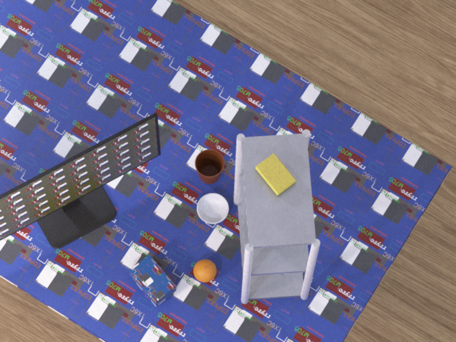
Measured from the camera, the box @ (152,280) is 5.3 m away.
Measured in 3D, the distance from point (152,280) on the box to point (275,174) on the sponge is 0.7 m.
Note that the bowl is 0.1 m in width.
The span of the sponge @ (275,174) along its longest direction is 0.1 m.
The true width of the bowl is 0.1 m.
